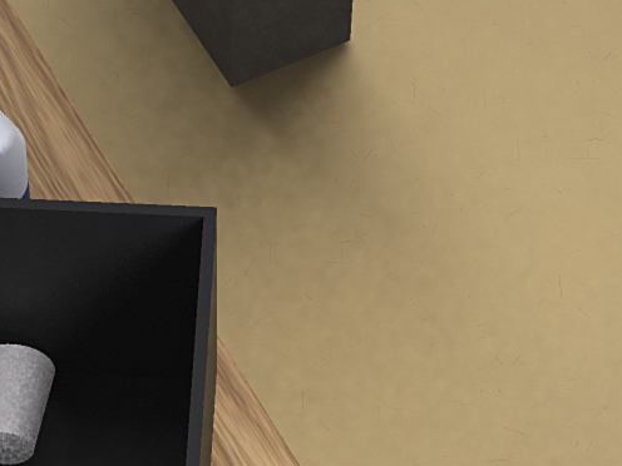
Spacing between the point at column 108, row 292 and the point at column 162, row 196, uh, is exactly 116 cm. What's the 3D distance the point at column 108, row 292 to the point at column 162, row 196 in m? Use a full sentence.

The point at column 108, row 292 and the point at column 162, row 196 are 1.16 m apart.

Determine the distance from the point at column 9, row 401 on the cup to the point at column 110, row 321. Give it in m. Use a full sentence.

From the point at column 9, row 401 on the cup to the point at column 110, row 321 it is 0.1 m.

